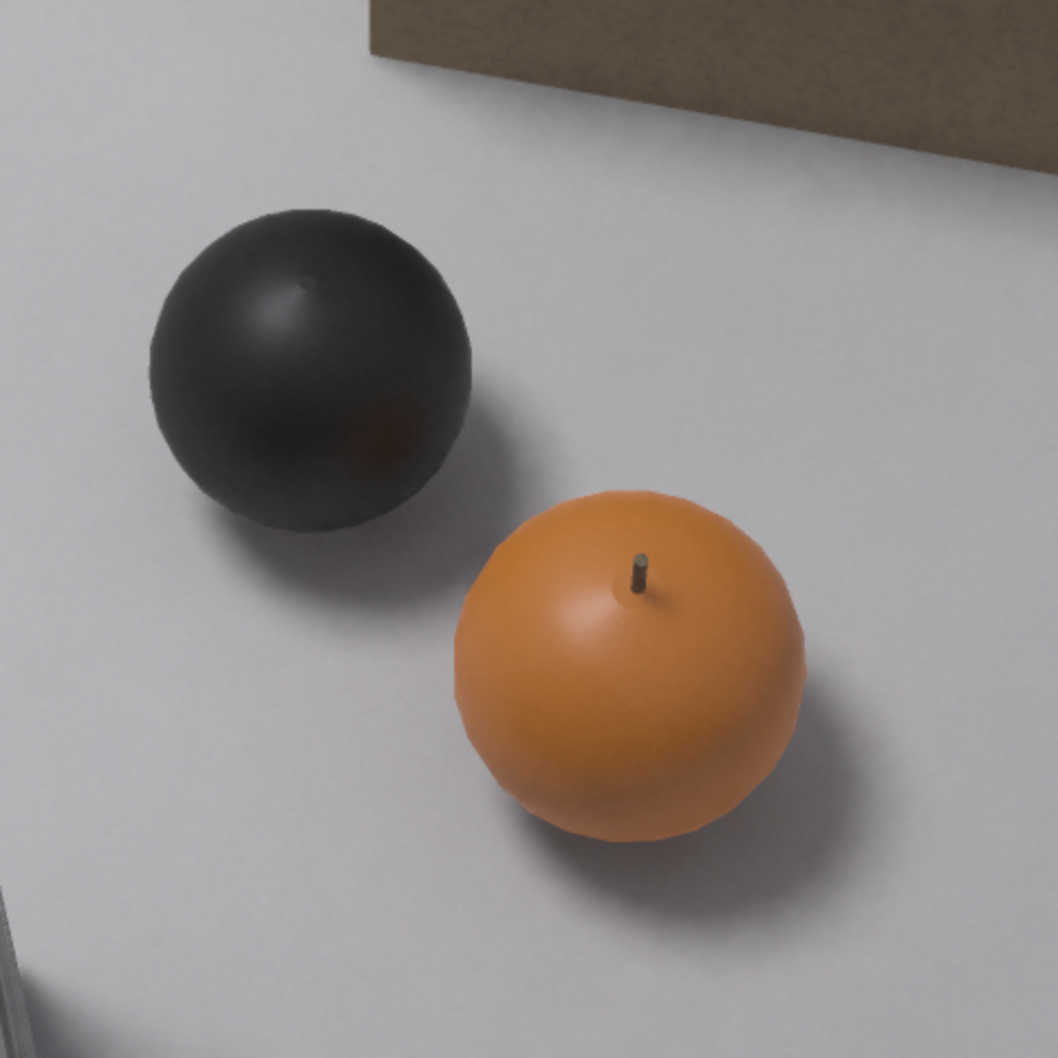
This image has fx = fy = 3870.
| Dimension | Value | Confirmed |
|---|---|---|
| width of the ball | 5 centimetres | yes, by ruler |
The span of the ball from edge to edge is 5 centimetres.
